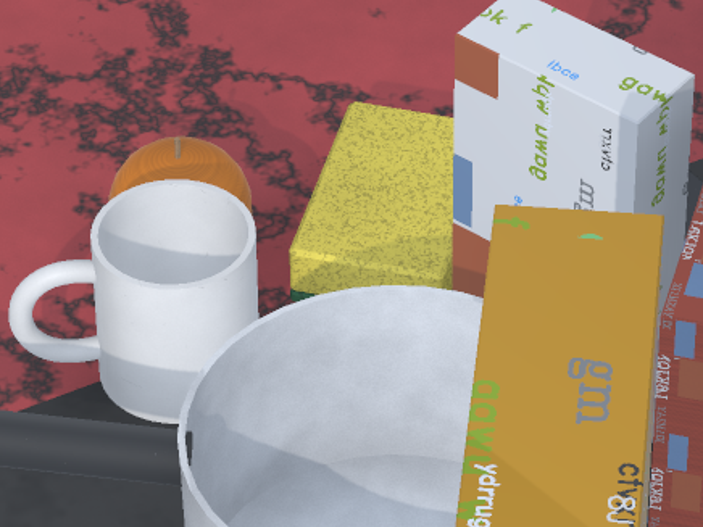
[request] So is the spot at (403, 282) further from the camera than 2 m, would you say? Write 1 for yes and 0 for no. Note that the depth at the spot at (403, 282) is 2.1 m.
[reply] 1
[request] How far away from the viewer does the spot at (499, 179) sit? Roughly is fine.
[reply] 2 m
